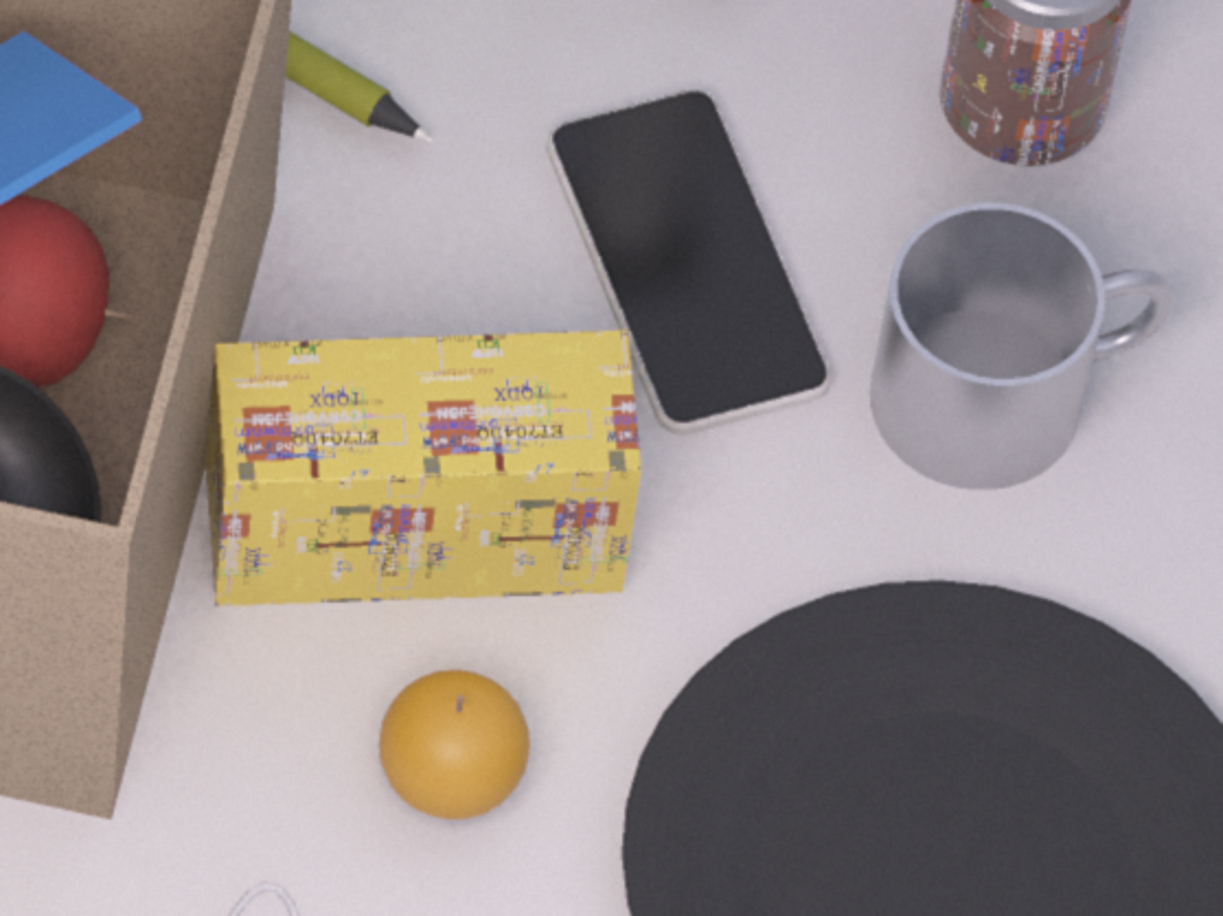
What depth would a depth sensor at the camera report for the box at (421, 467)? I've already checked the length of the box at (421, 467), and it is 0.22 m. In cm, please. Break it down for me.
Physical span = 22.0 cm (as stated)
Edge pixels: (206, 475), (638, 460)
Span in the image = √((638 − 206)² + (475 − 460)²) = 432 px
Focal length ≈ 9620 px
Distance from the camera = focal length × physical span / span in the image = 9620 × 22.0 / 432 = 489.9 cm
